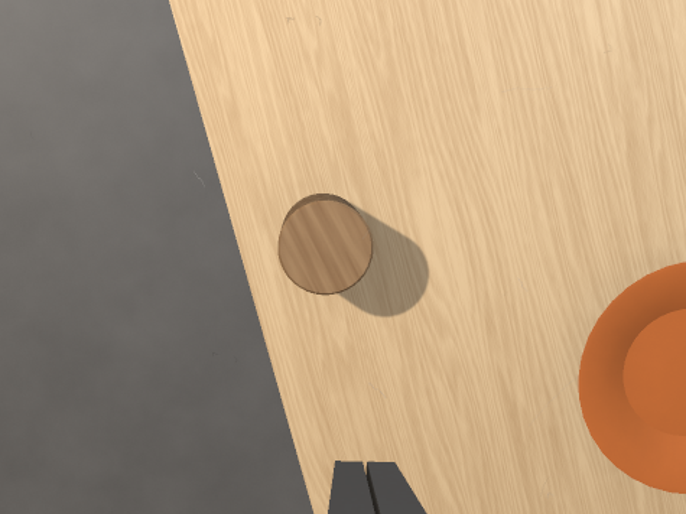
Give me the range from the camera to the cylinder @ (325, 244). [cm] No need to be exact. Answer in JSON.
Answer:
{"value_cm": 36}
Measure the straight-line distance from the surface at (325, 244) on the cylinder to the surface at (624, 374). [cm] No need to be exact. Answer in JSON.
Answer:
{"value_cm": 21}
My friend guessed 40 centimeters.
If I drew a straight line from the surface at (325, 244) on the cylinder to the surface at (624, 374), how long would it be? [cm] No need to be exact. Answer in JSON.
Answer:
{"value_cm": 21}
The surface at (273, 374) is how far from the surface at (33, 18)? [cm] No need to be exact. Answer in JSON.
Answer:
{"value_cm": 26}
